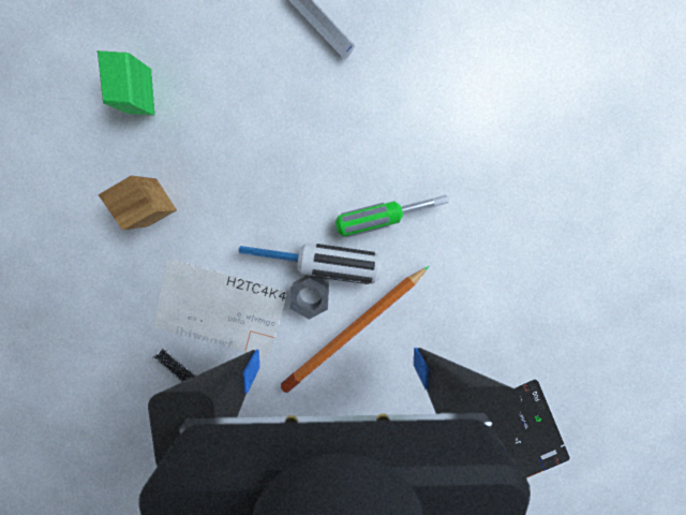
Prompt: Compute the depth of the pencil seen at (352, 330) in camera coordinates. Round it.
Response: 0.2 m

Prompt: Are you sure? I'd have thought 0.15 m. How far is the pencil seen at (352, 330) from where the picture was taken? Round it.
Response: 0.2 m

